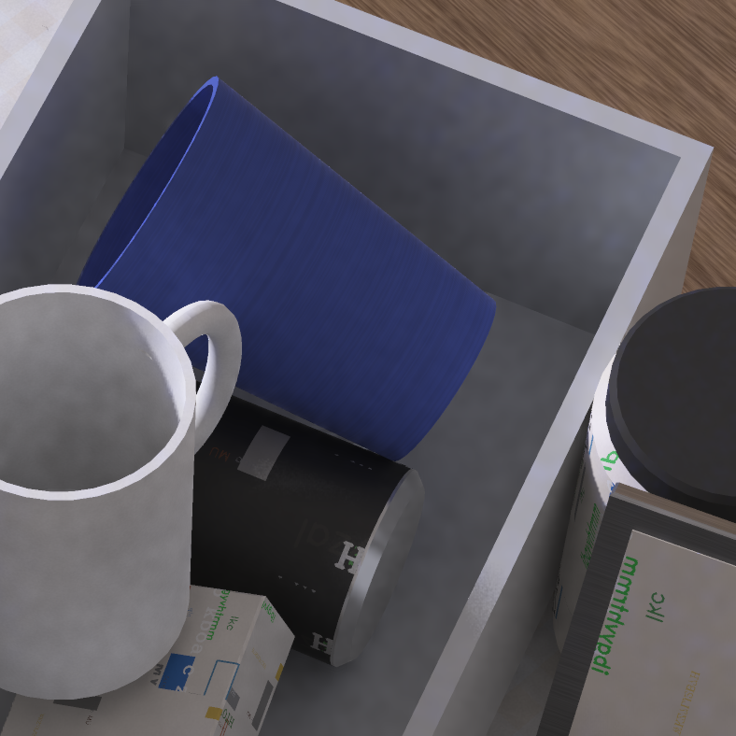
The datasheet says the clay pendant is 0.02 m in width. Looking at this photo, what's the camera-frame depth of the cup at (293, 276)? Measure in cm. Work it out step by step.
Physical size ≈ 6.7 cm
Edge pixels: (238, 373), (356, 189)
Size in pixels = √((356 − 238)² + (373 − 189)²) = 219 px
Focal length ≈ 5100 px
Distance = focal length × physical size ÷ size in pixels = 5100 × 6.7 ÷ 219 = 156.0 cm
